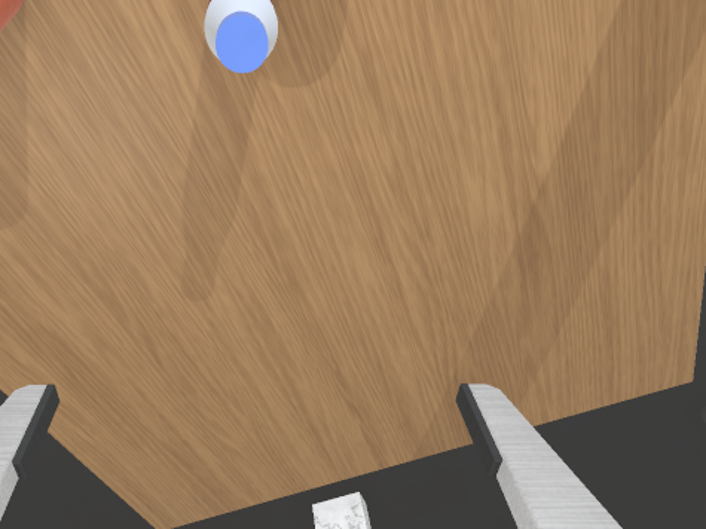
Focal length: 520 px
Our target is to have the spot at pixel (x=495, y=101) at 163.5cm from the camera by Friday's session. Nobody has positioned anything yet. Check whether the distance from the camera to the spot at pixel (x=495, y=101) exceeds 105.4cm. No.
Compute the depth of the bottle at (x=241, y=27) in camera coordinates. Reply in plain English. 29.3cm or so.
